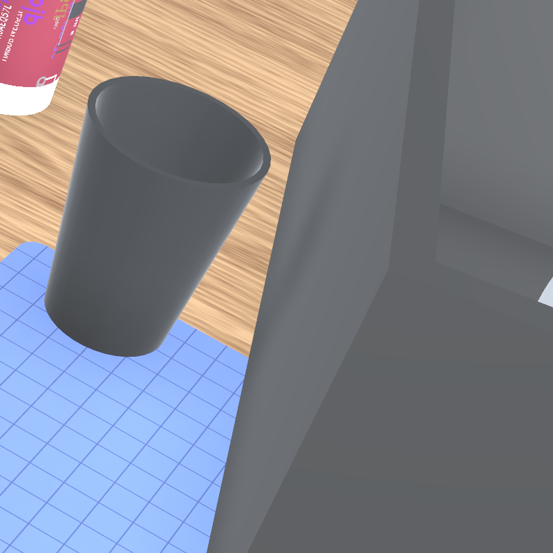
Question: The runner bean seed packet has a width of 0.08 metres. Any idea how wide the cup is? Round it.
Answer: ~0.06 metres

